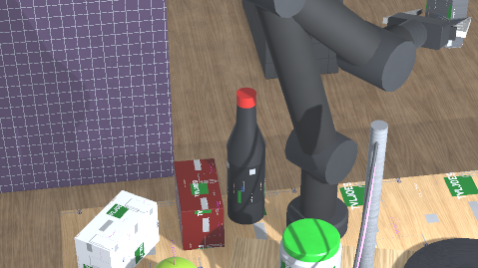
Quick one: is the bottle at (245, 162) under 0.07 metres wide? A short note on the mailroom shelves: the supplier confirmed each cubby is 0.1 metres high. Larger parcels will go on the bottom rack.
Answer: yes
